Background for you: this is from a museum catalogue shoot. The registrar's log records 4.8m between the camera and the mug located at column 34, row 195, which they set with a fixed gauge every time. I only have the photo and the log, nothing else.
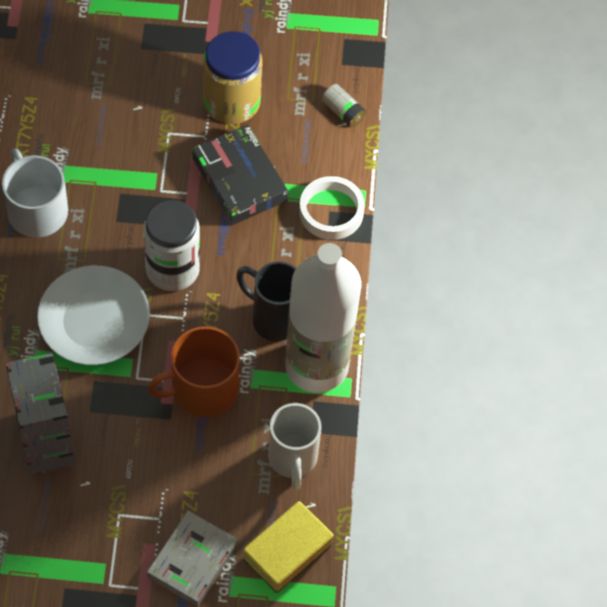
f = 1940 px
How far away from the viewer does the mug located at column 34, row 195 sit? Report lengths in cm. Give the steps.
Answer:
Distance = 480.0 cm (given)
There's nothing to calculate: the depth is 480.0 cm.
